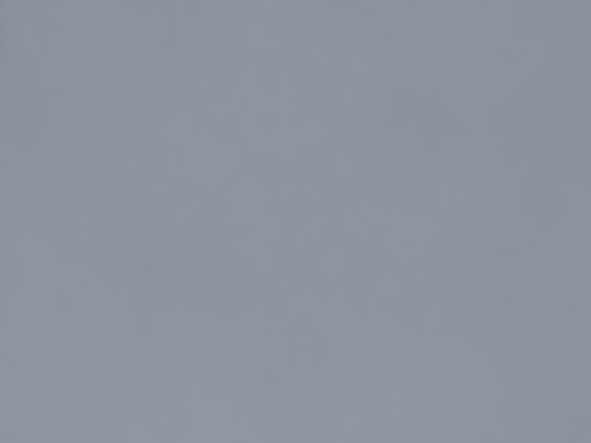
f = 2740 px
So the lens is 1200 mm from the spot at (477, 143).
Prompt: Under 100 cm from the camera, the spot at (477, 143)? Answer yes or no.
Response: no

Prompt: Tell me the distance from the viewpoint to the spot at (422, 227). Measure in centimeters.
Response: 118.4

